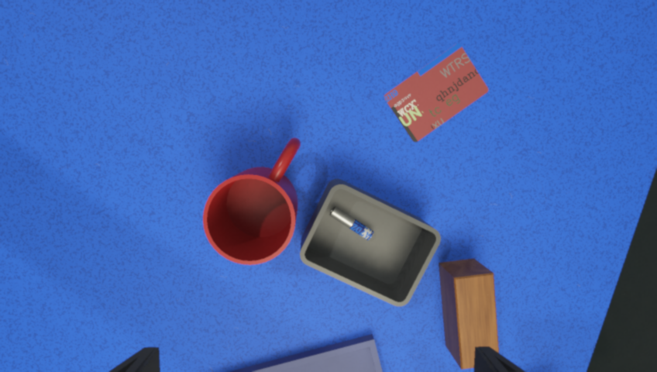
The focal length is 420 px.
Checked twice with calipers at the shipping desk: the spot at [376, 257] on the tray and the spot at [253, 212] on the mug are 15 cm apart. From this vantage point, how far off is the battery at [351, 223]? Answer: 47.4 cm
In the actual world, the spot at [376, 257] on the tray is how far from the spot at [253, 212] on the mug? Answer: 15 cm
